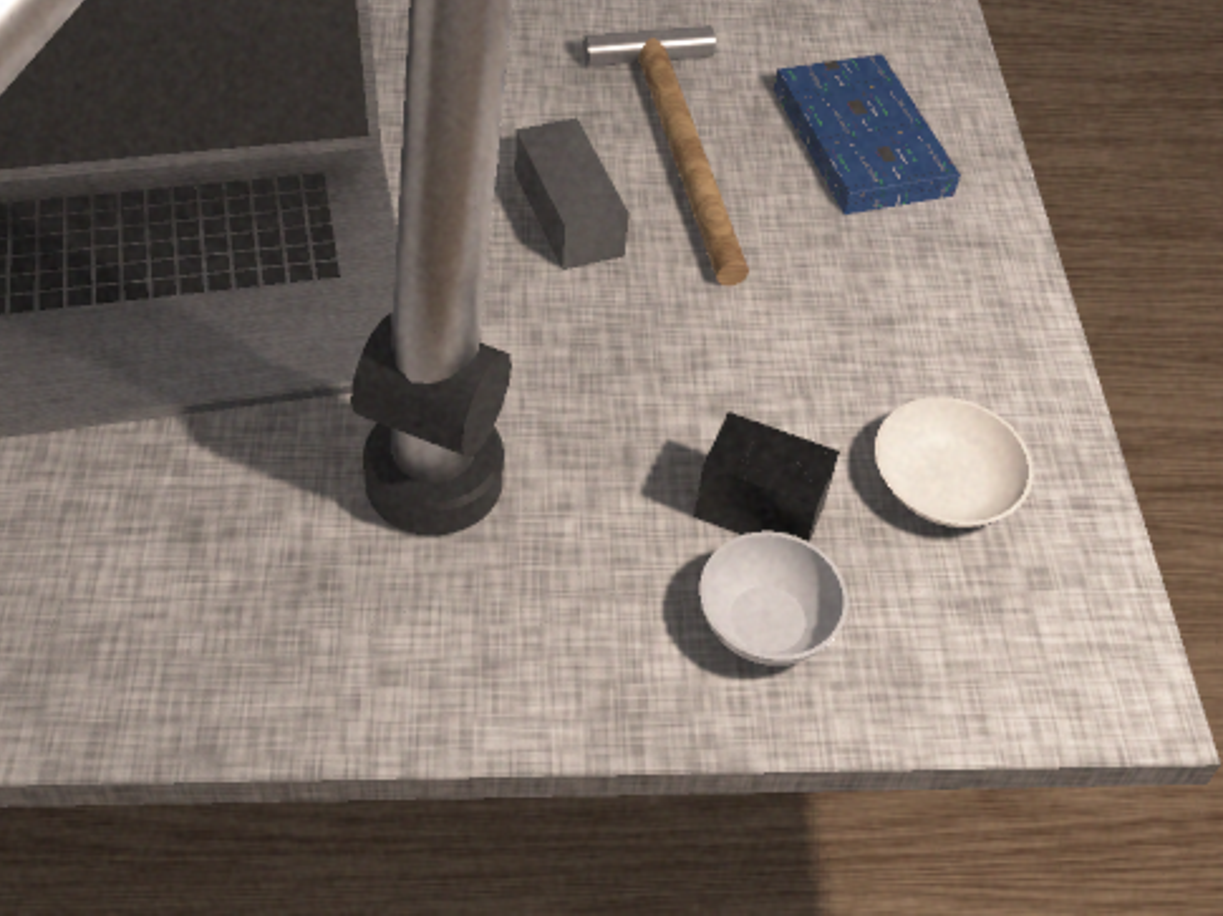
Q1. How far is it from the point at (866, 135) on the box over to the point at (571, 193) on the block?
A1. ~263mm

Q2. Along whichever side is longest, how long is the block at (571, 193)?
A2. ~118mm

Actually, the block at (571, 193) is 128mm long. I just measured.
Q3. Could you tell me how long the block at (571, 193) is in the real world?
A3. 128mm

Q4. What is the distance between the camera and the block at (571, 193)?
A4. ~1303mm

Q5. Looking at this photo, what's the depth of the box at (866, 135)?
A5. ~1421mm

